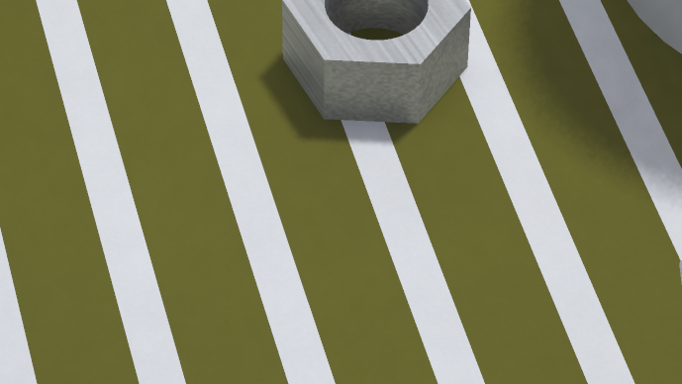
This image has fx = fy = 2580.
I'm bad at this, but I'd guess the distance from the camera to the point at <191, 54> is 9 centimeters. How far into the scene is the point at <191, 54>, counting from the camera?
Approximately 51.9 centimeters.
